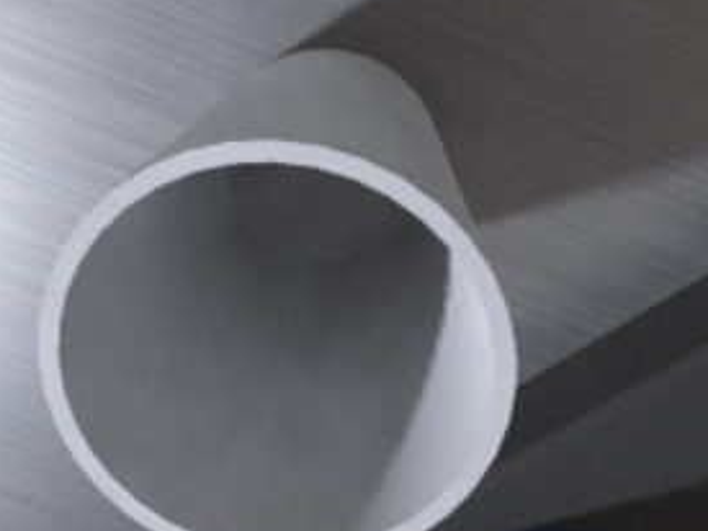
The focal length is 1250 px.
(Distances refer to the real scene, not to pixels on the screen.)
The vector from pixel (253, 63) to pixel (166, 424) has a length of 88 millimetres.
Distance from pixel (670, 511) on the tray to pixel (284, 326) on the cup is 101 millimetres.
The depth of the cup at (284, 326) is 233 millimetres.
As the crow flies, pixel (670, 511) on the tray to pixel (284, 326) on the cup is 101 millimetres.
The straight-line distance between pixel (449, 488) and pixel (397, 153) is 47 millimetres.
